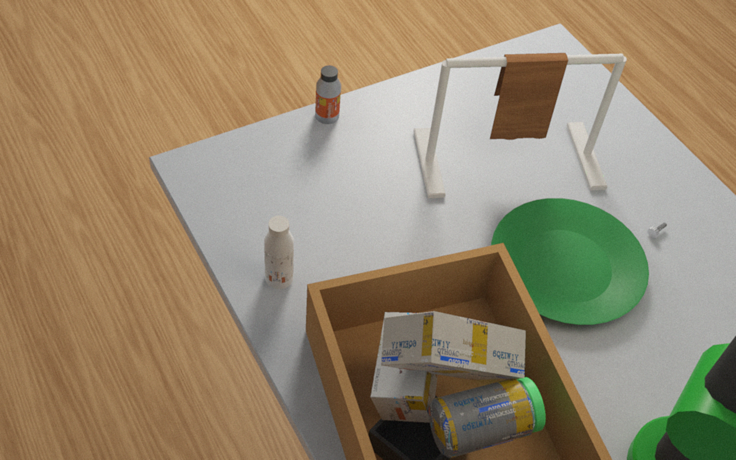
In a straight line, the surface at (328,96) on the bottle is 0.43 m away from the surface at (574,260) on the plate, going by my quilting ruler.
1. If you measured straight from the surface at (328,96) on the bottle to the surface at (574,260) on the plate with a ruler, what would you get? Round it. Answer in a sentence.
The 3D distance between the surface at (328,96) on the bottle and the surface at (574,260) on the plate comes to 0.43 m.
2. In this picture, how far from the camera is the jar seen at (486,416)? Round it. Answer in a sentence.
In camera coordinates, the jar seen at (486,416) has a depth of 0.98 m.
